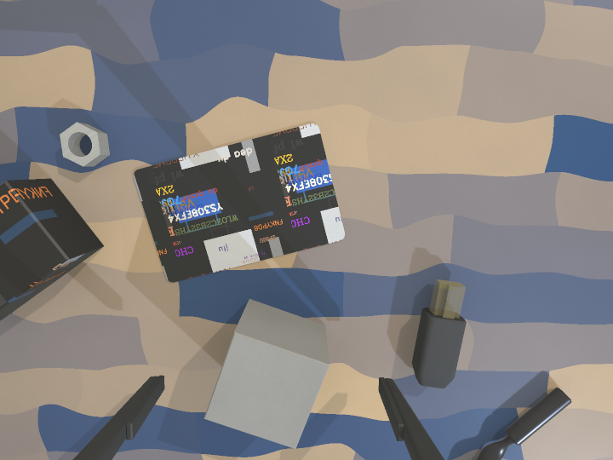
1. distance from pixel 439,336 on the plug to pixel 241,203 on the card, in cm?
10.6 cm
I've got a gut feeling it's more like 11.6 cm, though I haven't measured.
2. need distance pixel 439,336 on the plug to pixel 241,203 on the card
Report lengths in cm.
10.6 cm
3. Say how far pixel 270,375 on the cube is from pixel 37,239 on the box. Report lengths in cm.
10.5 cm
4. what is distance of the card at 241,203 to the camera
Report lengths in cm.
17.6 cm
